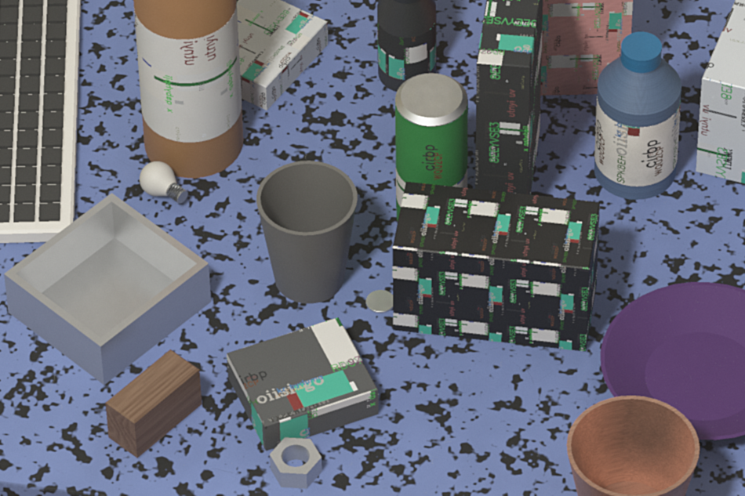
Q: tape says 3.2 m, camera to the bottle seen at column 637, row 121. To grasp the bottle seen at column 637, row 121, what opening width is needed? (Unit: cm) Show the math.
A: Depth ≈ 320.0 cm (from the question)
Edges: (596, 113), (679, 118)
Size in pixels = √((679 - 596)² + (118 - 113)²) = 83 px
Focal length ≈ 4240 px
Physical size = depth × size in pixels / focal length = 320.0 × 83 / 4240 = 6.3 cm
